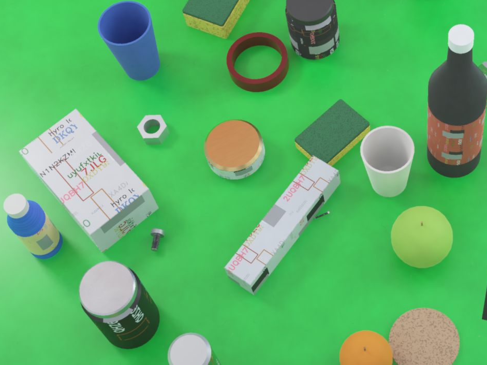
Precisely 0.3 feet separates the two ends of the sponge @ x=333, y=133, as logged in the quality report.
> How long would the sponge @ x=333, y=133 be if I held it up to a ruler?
0.3 feet, as you mentioned.
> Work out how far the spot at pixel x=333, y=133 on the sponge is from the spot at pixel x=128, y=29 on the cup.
It comes to 1.1 feet.
